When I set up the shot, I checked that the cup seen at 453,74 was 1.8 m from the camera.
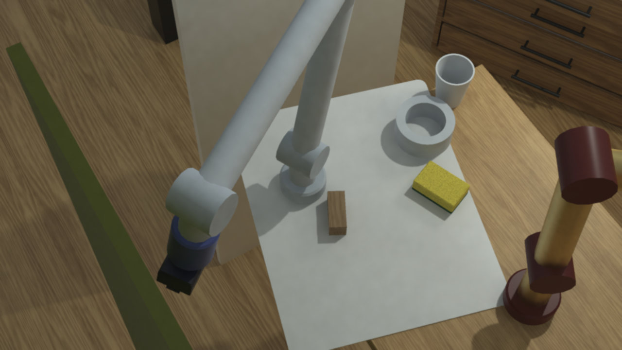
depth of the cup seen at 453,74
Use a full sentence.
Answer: Relative to the camera, the cup seen at 453,74 sits at a depth of 1.8 m.
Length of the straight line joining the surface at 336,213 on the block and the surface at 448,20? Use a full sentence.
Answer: The surface at 336,213 on the block and the surface at 448,20 are 1.34 m apart.
